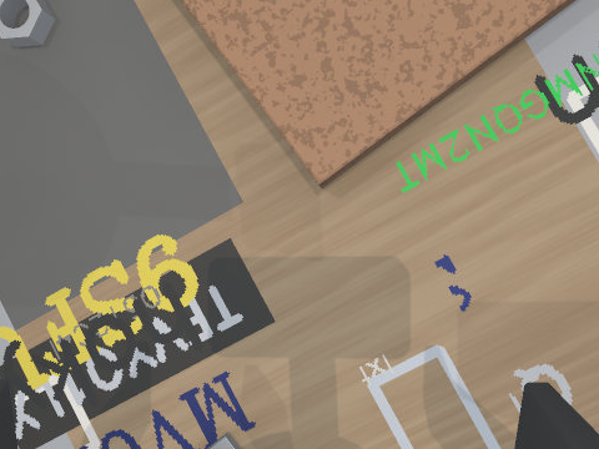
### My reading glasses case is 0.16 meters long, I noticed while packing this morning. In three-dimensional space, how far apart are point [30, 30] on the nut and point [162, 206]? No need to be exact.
The distance is about 0.08 meters.

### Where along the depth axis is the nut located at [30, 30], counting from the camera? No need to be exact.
It's about 0.21 meters away.

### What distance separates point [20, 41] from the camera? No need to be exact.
Roughly 0.21 meters.

